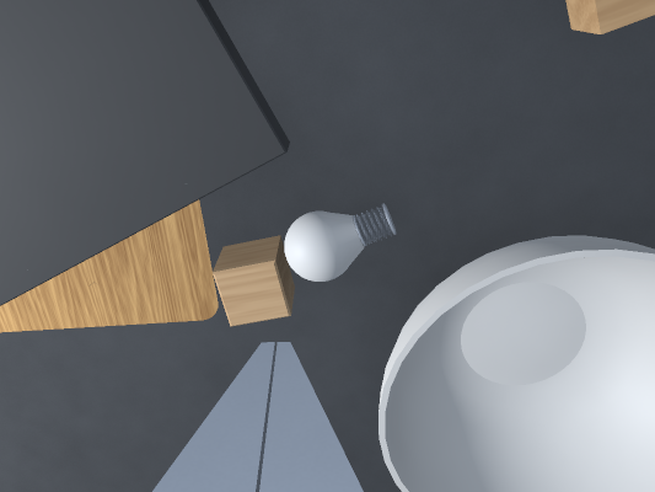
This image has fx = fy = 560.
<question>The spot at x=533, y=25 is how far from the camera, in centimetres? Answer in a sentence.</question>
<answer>Its depth is about 25.6 cm.</answer>
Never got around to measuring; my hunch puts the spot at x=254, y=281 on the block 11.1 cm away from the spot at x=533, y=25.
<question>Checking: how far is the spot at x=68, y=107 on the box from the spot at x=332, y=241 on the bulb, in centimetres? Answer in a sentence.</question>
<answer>I get 13.6 cm.</answer>
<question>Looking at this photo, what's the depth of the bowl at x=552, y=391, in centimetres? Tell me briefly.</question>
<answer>Estimated at 33.4 cm.</answer>
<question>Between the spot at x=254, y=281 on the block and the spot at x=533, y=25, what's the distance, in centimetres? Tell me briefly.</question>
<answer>approx 17.6 cm</answer>
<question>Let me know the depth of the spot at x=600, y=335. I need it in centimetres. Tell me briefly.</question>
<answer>31.8 cm.</answer>
